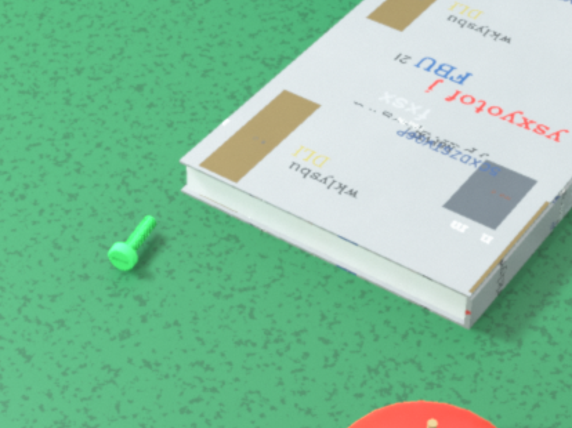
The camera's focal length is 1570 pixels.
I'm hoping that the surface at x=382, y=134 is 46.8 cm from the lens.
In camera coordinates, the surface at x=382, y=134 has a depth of 56.3 cm.
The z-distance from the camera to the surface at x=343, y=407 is 48.8 cm.
